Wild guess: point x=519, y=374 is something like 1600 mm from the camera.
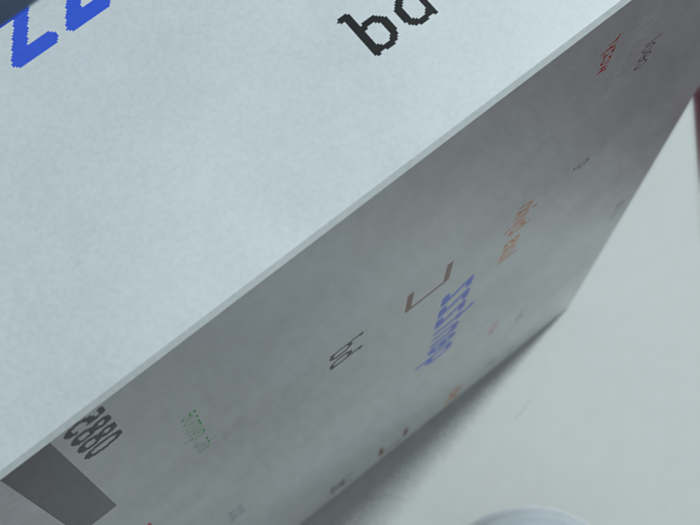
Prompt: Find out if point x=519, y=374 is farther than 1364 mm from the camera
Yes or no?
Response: no

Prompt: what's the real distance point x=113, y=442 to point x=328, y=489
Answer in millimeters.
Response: 230

